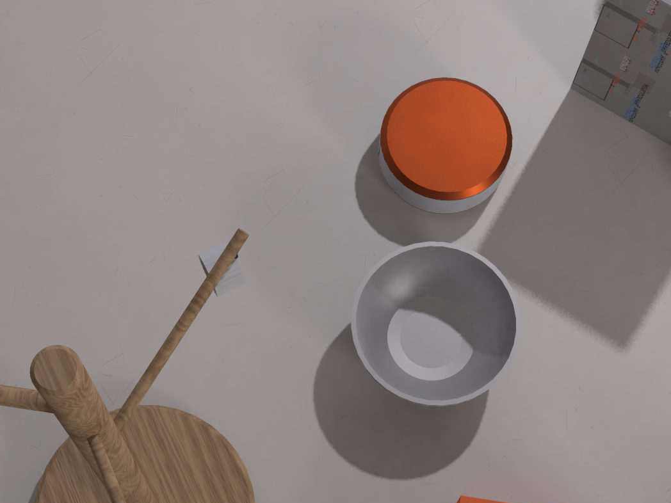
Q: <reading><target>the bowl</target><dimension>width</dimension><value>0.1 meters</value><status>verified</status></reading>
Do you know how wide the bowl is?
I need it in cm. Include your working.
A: Actual size = 10.0 cm (given)
No estimate is needed, so the answer is 10.0 cm.
